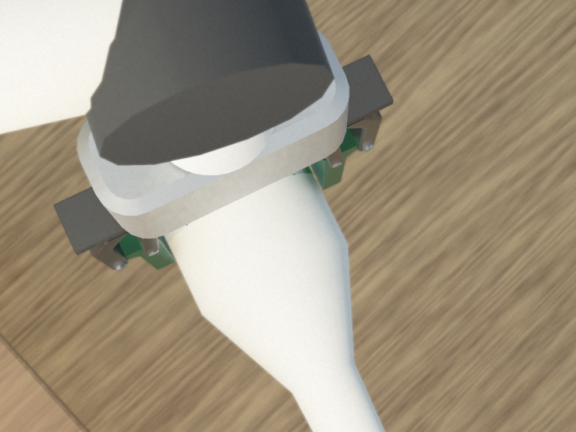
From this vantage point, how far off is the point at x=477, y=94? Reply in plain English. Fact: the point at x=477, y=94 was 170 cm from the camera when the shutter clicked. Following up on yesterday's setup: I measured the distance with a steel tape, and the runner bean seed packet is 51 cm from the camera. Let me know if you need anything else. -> That's 170 cm.
